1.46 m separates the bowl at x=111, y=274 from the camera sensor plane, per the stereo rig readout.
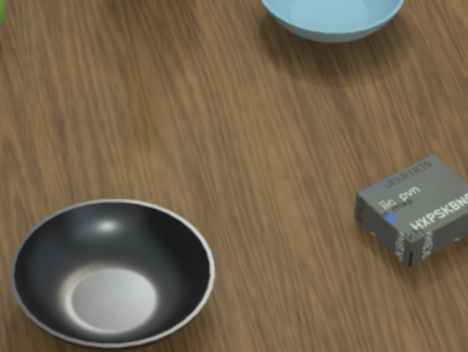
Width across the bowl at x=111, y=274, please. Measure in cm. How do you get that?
Depth = 146.0 cm (as stated)
Edge pixels: (10, 275), (214, 275)
Apparent size = 214 - 10 = 204 px
Focal length ≈ 1980 px
True size = depth * apparent size / focal length = 146.0 * 204 / 1980 = 15.0 cm
